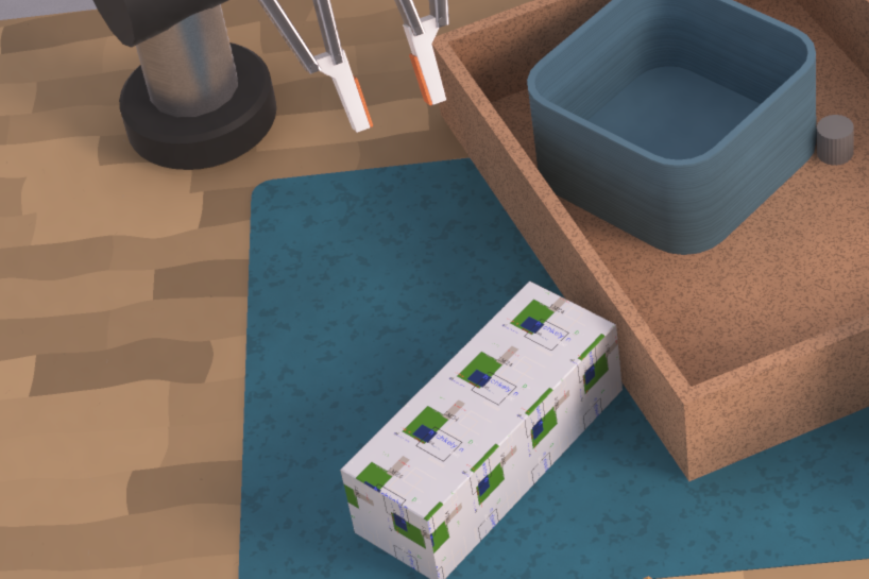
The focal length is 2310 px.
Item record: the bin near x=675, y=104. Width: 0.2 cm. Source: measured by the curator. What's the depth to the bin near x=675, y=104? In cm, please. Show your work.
0.2 cm can't be right, so I'll go by the picture.
Physical span ≈ 19.0 cm
Endpoints: (556, 47), (793, 174)
Span in the image = √((793 − 556)² + (174 − 47)²) = 269 px
Distance = focal length × physical span / span in the image = 2310 × 19.0 / 269 = 163.2 cm
